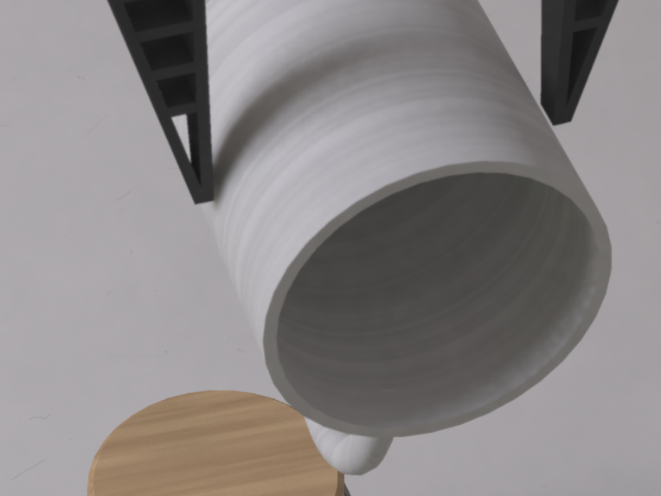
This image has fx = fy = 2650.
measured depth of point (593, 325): 103.6cm.
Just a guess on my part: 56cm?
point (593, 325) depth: 103.6cm.
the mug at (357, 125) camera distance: 55.6cm.
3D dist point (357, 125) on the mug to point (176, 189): 54.5cm.
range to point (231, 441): 80.2cm.
